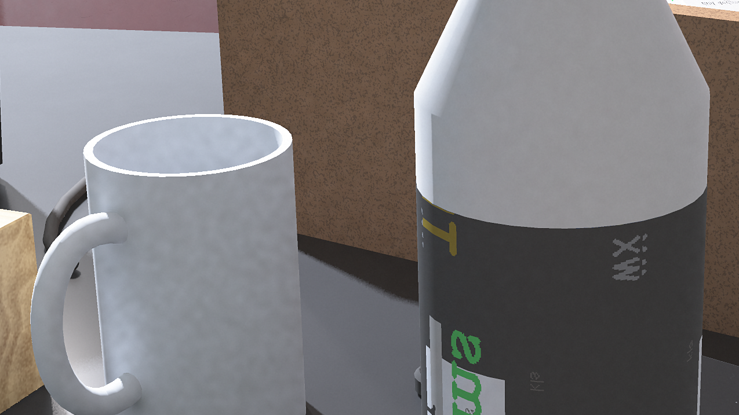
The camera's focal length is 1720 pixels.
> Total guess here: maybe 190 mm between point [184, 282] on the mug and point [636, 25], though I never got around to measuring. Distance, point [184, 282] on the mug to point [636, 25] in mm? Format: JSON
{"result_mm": 209}
